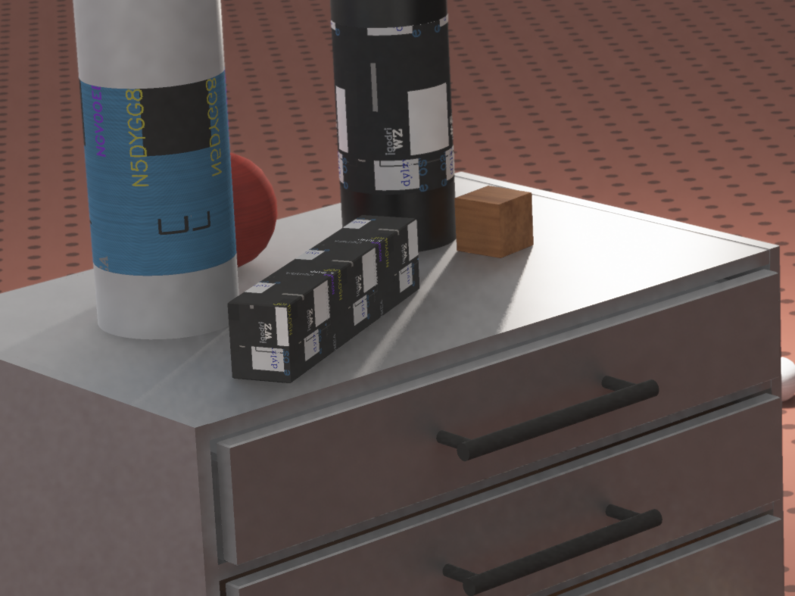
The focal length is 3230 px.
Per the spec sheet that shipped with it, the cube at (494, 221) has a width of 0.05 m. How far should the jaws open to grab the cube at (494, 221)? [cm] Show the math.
True size = 5.0 cm (your figure)
There's nothing to calculate: the width is 5.0 cm.
